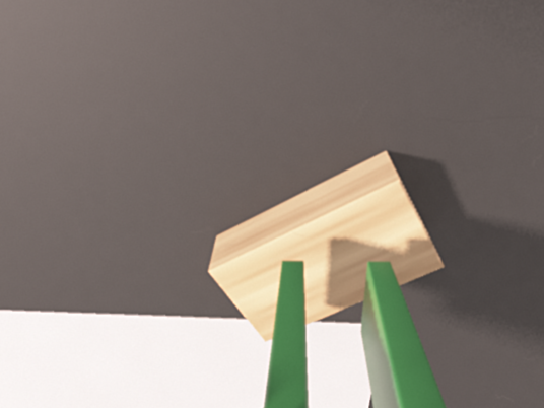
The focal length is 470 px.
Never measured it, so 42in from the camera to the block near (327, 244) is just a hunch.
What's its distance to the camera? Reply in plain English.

It's about 4.7in away.

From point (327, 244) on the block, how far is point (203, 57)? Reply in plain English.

I'd say 2.2in.

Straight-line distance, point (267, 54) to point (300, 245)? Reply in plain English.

~1.9in

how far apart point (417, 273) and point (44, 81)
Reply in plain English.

Around 4.3in, point to point.

